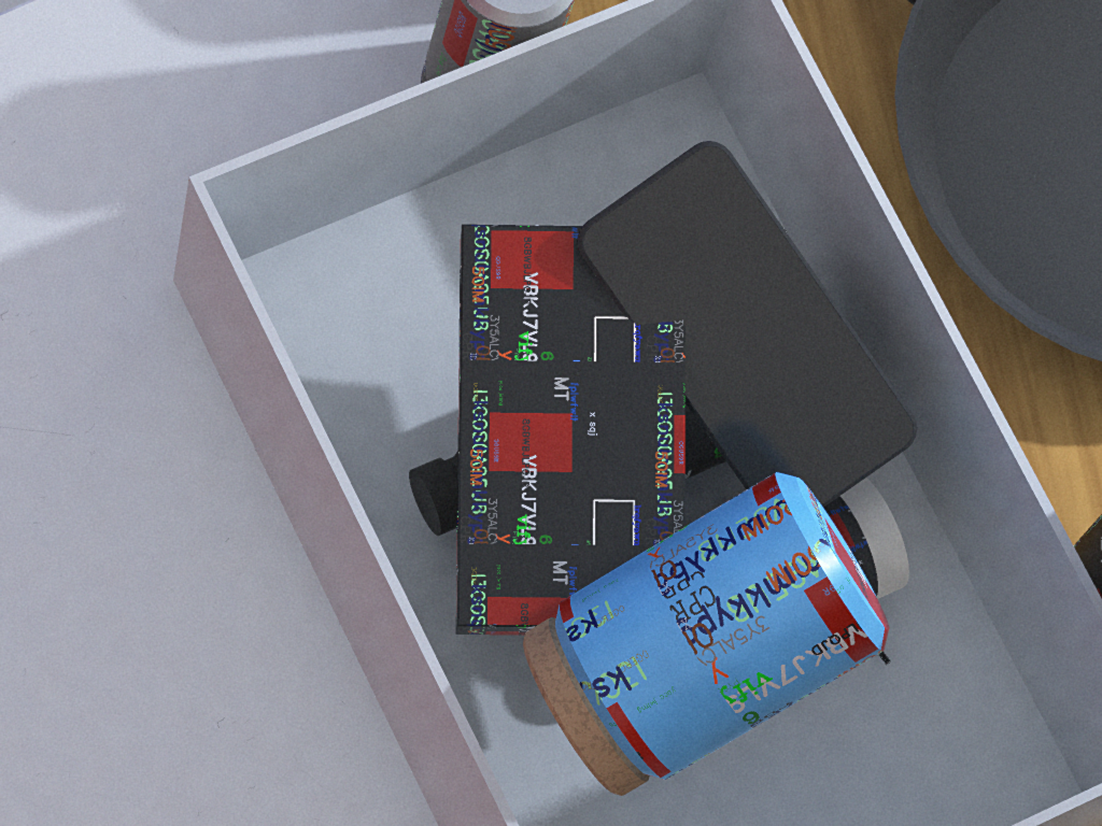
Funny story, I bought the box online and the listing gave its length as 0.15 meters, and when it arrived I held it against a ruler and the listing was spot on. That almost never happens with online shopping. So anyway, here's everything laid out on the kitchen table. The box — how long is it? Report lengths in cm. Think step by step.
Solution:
Real span ~ 15.0 cm (as stated)
So the length is 15.0 cm.
